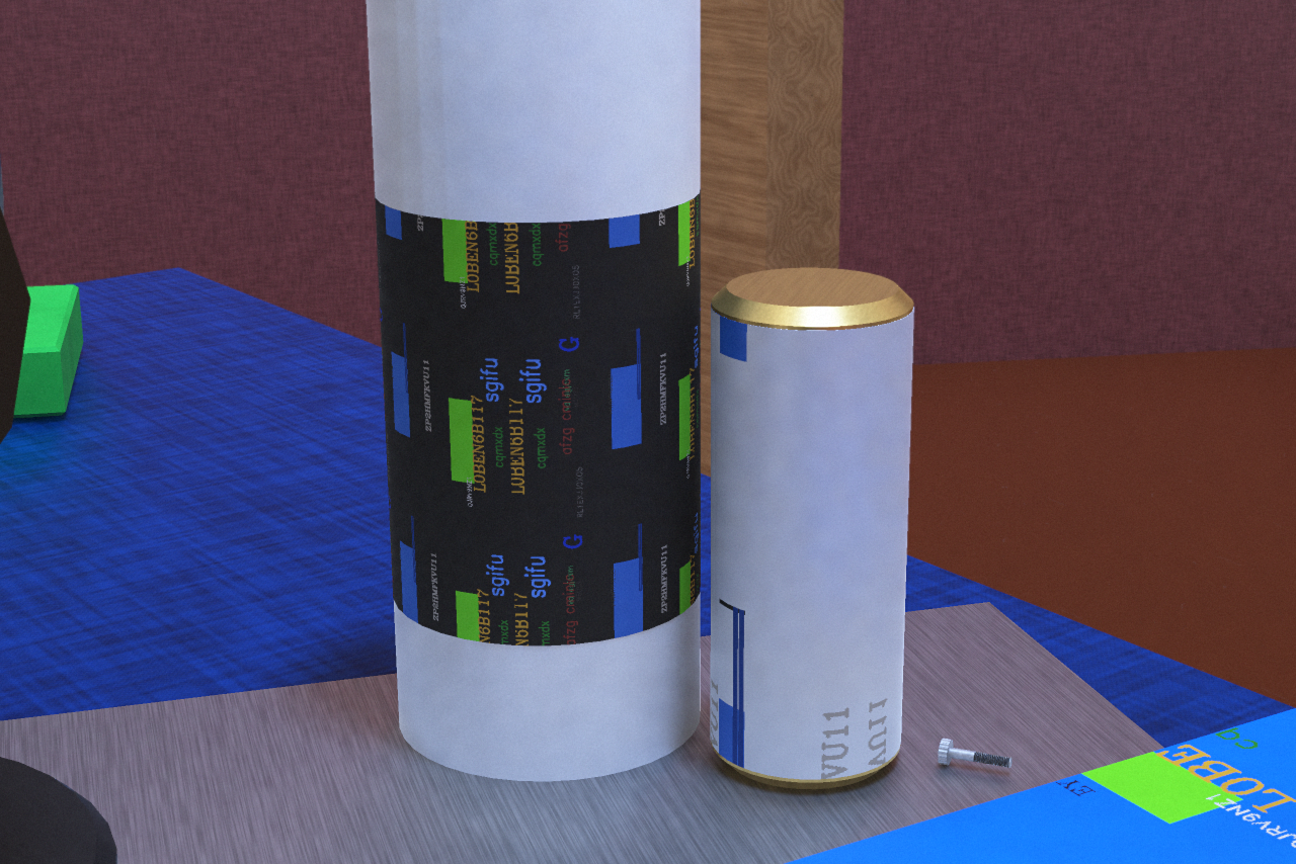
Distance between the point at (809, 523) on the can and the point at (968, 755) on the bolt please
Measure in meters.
approx. 0.088 m
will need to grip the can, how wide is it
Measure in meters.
approx. 0.052 m
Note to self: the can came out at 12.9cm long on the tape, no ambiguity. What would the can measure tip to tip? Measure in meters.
0.129 m
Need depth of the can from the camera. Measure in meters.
approx. 0.511 m
